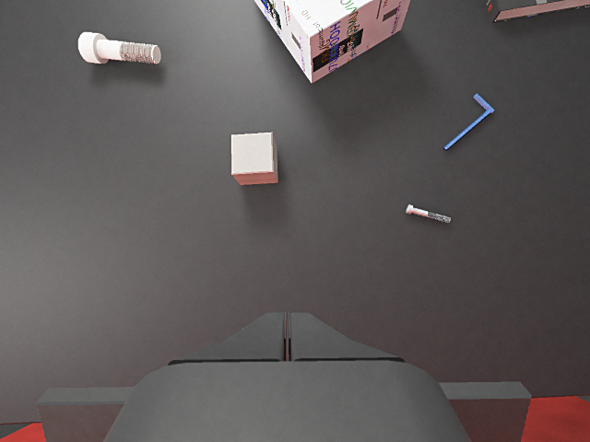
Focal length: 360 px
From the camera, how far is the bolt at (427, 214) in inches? 14.3
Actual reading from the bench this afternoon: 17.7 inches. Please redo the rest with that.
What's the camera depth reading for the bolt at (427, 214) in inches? 17.7
